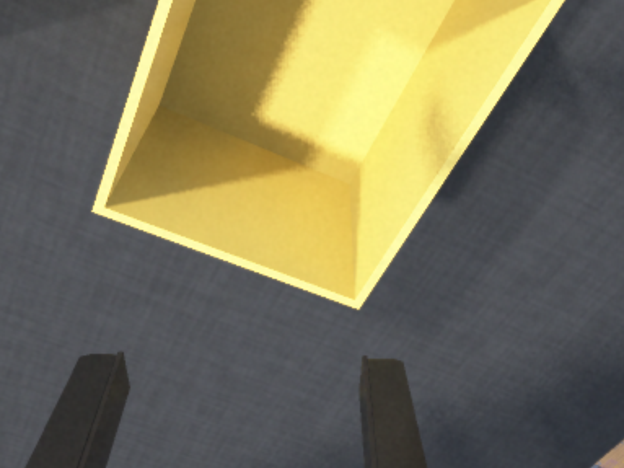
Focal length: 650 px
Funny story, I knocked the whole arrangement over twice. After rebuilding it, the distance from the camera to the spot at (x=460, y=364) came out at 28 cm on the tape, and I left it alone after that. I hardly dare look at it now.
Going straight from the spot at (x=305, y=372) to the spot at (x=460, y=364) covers 6.7 cm.
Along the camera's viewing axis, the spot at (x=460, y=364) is 28 cm out.
